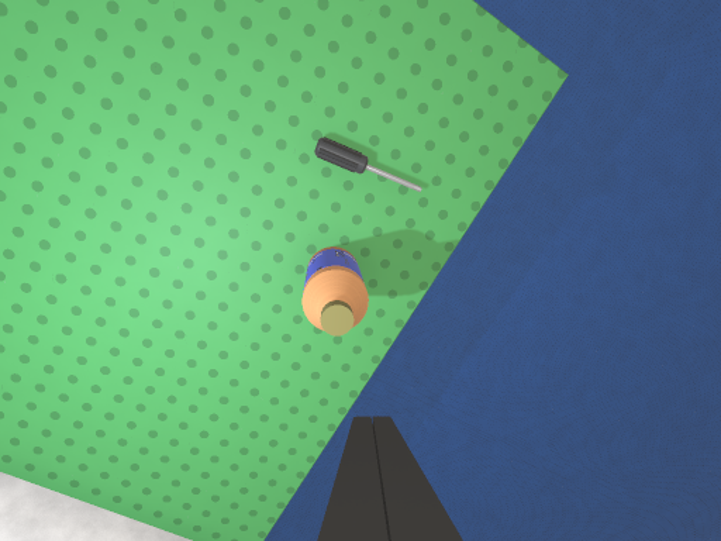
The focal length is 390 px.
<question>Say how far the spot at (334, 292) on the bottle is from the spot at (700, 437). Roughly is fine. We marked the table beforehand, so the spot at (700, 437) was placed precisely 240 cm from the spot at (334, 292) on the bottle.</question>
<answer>240 cm</answer>
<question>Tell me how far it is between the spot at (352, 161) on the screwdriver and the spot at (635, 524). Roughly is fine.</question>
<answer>about 255 cm</answer>
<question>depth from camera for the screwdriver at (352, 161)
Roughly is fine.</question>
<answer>about 55 cm</answer>
